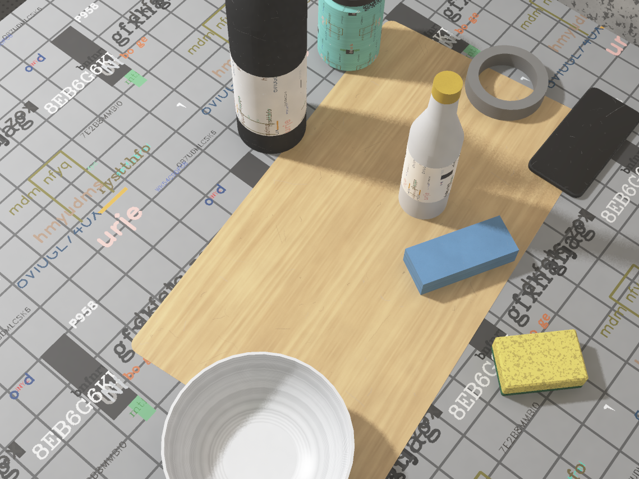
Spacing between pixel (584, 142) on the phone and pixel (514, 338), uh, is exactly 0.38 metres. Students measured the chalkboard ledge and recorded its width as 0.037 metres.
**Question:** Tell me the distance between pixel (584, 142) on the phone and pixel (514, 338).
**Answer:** 0.38 metres

